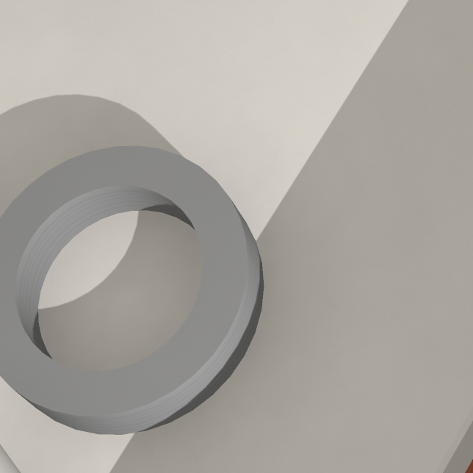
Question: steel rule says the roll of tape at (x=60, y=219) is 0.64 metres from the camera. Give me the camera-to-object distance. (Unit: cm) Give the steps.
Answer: Distance ≈ 64.0 cm, as given
No estimate is needed, so the answer is 64.0 cm.
